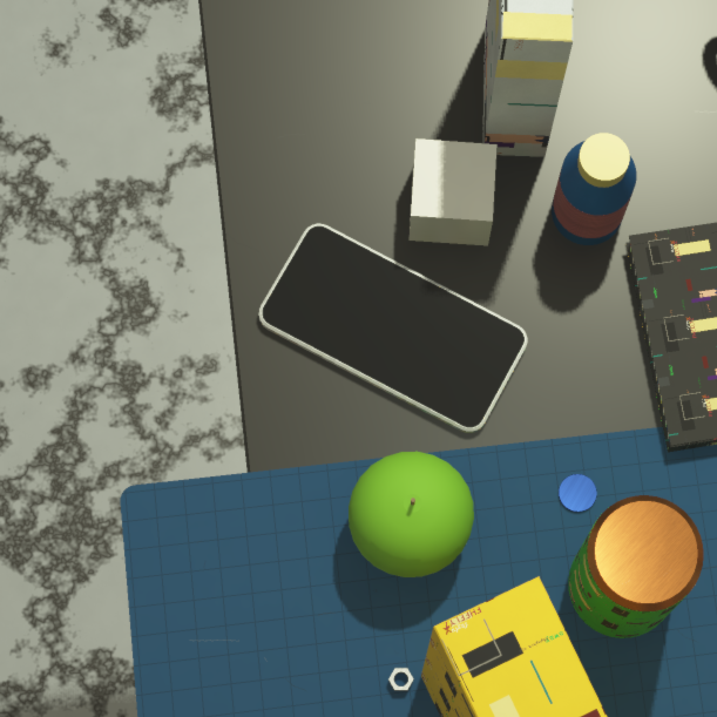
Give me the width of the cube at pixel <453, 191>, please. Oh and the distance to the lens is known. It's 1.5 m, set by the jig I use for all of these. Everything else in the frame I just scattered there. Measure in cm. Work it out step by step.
Depth ≈ 150.0 cm (your figure)
Edges: (412, 189), (492, 195)
Apparent size = √((492 - 412)² + (195 - 189)²) = 80 px
Focal length ≈ 2210 px
Physical size = depth · apparent size / focal length = 150.0 · 80 / 2210 = 5.4 cm
